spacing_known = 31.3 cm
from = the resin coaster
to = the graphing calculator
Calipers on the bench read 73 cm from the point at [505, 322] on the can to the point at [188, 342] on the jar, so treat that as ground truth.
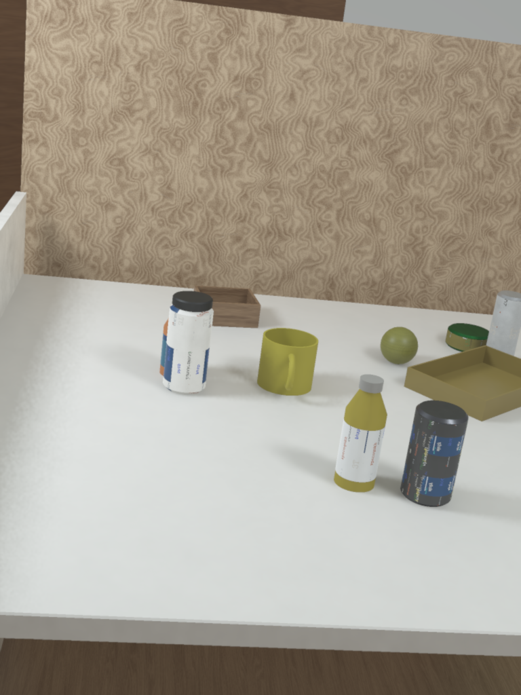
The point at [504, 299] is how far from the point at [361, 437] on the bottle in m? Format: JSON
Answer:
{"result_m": 0.73}
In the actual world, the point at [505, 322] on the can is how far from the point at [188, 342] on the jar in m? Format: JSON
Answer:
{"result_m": 0.73}
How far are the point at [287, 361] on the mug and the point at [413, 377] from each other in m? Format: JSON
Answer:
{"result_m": 0.275}
